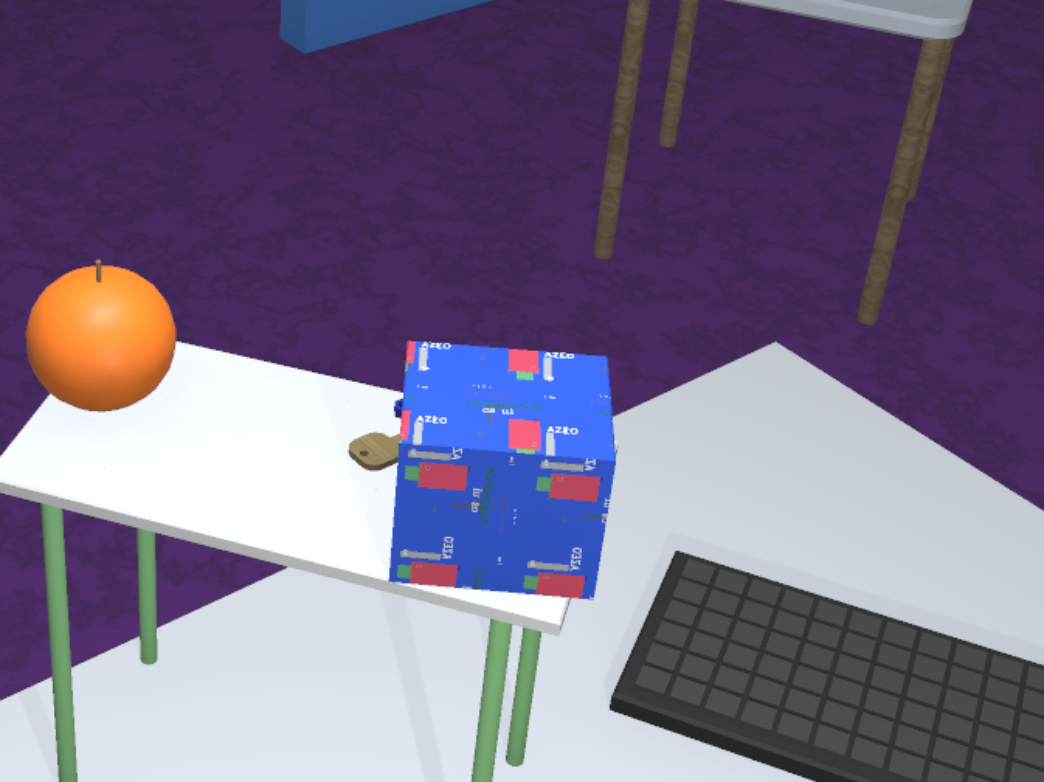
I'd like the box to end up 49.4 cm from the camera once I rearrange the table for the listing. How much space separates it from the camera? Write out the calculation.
Physical size ≈ 8.3 cm
Edges: (397, 461), (612, 479)
Apparent size = √((612 − 397)² + (479 − 461)²) = 216 px
Focal length ≈ 1780 px
Depth = focal length × physical size ÷ apparent size = 1780 × 8.3 ÷ 216 = 68.4 cm
